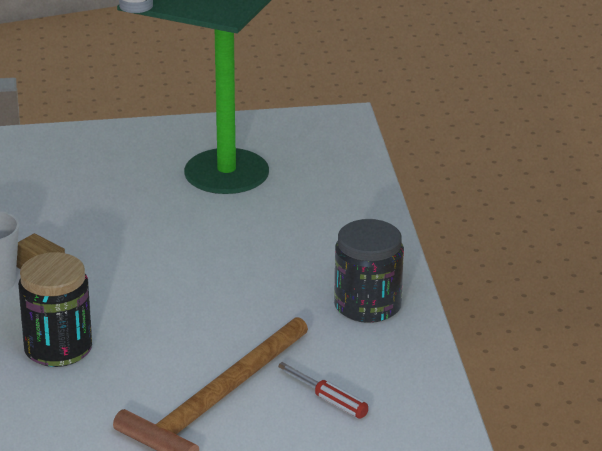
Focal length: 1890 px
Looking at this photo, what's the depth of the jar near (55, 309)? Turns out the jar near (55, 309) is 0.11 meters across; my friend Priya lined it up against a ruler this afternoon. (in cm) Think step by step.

Physical span = 11.0 cm (from the question)
Opposite edges: (20, 312), (89, 307)
Span in pixels = √((89 − 20)² + (312 − 307)²) = 69 px
Distance = focal length × physical span / span in pixels = 1890 × 11.0 / 69 = 301.3 cm
